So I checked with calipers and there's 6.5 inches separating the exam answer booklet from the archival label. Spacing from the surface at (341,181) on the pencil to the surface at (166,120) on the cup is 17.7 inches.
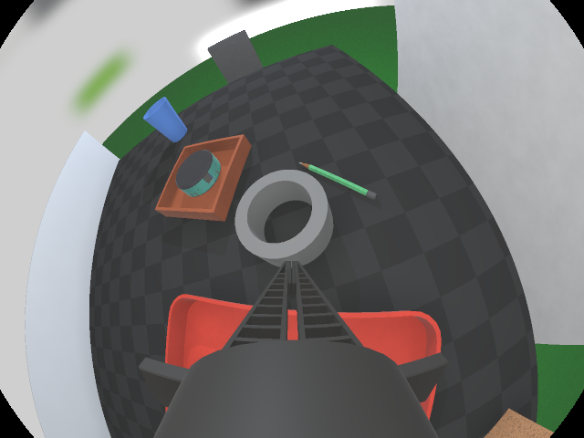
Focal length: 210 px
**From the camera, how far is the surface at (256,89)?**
18.5 inches

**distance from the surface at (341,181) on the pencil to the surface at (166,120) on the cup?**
17.7 inches

